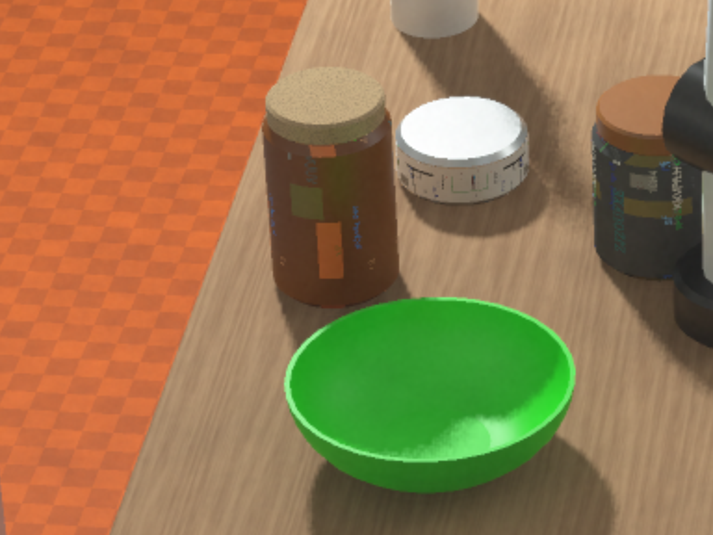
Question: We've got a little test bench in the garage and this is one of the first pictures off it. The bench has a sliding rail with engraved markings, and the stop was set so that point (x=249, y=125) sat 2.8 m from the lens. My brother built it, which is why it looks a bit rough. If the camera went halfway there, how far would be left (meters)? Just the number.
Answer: 1.4

